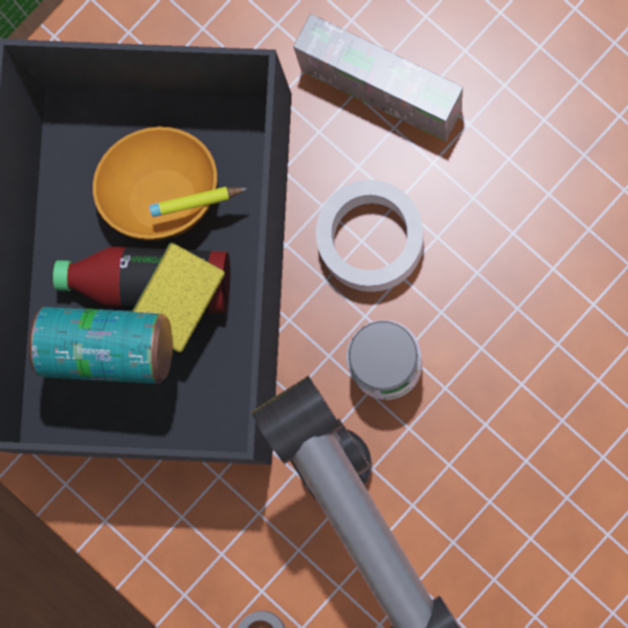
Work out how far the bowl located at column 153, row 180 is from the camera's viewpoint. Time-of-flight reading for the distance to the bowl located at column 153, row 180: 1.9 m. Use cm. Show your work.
Distance = 190.0 cm (given)
No estimate is needed, so the answer is 190.0 cm.
